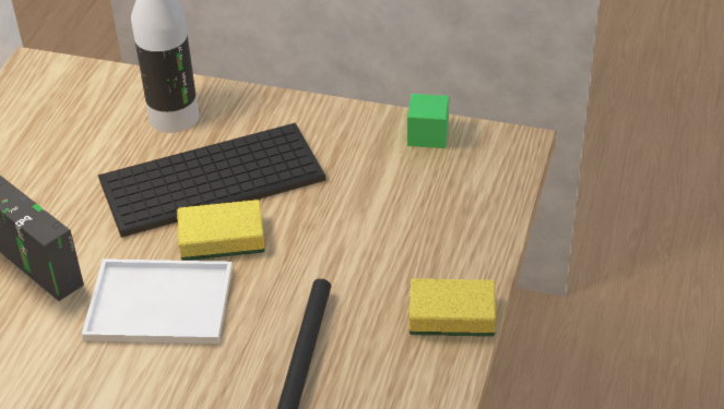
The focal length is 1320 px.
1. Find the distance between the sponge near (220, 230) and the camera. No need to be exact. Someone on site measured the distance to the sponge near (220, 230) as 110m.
About 1.8m, going by the photo. Is 110m a typo?
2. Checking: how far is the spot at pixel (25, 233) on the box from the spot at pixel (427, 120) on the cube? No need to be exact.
about 0.6m
